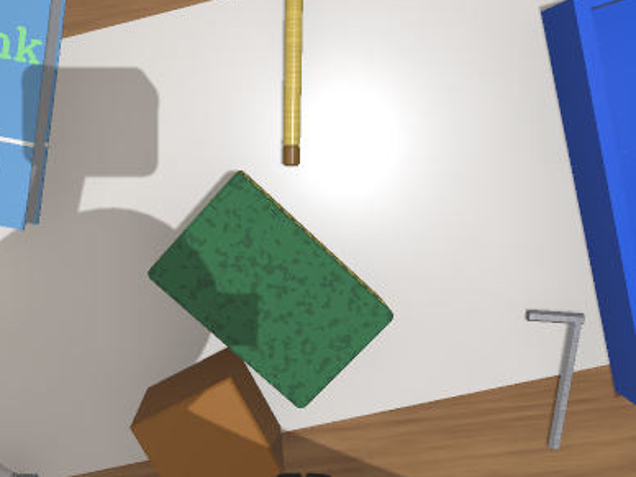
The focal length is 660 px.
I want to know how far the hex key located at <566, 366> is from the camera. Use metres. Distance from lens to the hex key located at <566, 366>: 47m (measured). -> That 47m doesn't fit this picture. I'd estimate 0.345m.
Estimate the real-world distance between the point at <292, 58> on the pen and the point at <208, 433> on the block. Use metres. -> Estimated: 0.173m.
